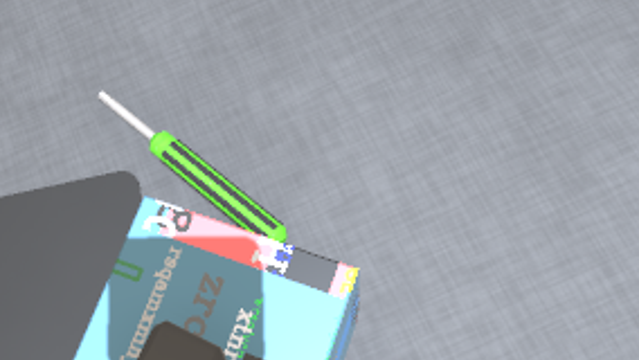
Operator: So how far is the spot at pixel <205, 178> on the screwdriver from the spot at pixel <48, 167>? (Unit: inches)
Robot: 3.2 inches
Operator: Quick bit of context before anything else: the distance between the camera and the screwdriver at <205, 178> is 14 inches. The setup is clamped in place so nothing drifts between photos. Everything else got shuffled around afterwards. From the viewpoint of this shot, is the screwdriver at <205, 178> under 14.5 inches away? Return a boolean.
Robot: True
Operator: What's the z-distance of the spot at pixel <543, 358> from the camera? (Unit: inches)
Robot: 13.4 inches
